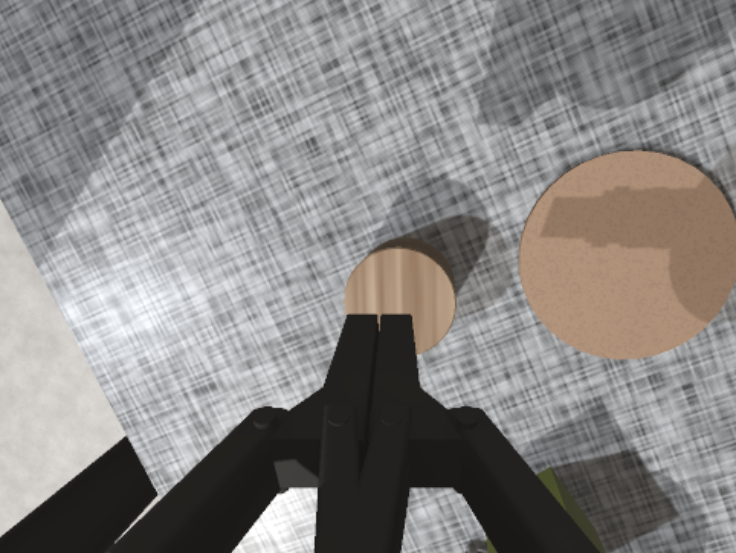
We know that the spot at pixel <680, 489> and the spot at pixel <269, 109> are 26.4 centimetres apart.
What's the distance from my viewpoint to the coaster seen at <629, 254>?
~18.1 centimetres
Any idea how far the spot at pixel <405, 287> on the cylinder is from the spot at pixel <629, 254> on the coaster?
~10 centimetres
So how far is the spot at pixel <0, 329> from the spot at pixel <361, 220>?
~150.9 centimetres
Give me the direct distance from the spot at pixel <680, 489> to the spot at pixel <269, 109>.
26.4 centimetres
